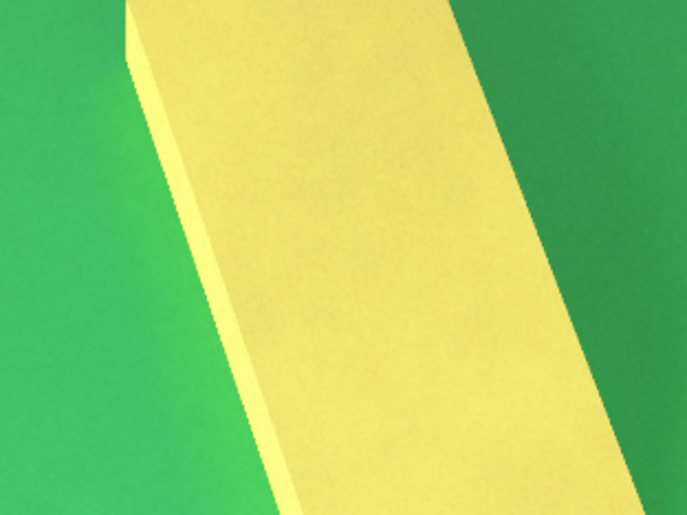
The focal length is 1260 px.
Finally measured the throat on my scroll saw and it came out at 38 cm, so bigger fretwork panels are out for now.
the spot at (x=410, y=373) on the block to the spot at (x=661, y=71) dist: 9.1 cm
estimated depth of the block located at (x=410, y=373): 21.5 cm
